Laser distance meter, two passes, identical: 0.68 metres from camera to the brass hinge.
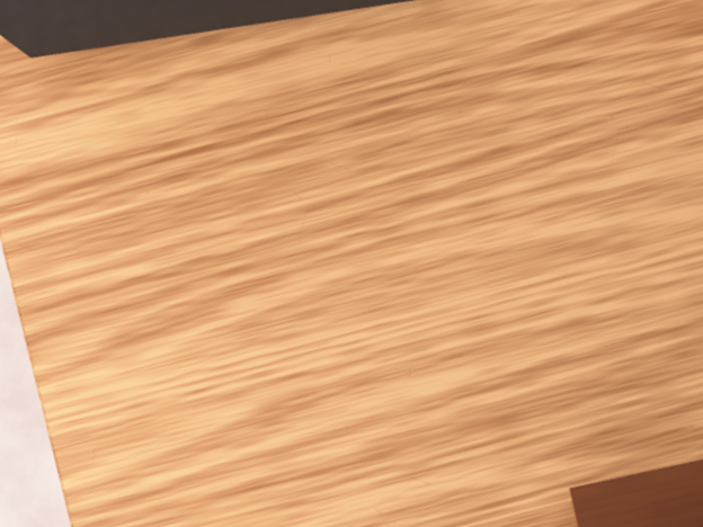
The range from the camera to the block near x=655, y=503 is 1.57 metres.
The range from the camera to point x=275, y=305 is 1.62 metres.
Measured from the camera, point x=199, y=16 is 1.57 metres away.
